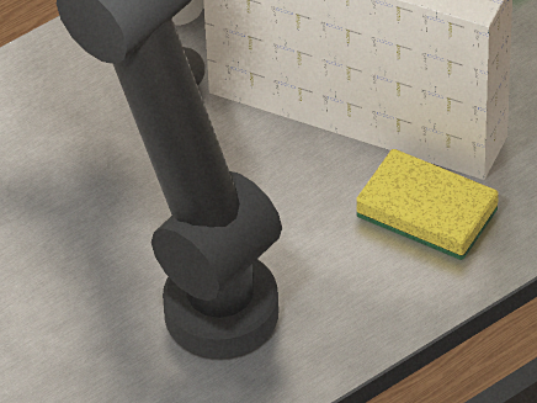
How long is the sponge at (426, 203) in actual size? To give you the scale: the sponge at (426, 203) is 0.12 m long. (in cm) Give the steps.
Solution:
Actual span ~ 12.0 cm (as stated)
There's nothing to calculate: the length is 12.0 cm.
